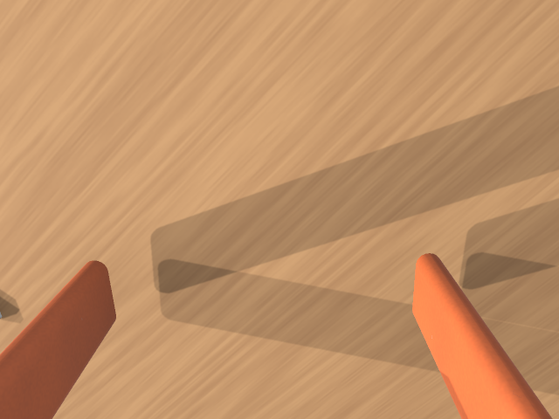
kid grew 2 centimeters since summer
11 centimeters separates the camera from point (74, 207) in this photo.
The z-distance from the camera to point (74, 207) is 11 centimeters.
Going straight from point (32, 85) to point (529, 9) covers 10.9 centimeters.
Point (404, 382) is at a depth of 12.3 centimeters.
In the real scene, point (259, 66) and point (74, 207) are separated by 5.6 centimeters, point to point.
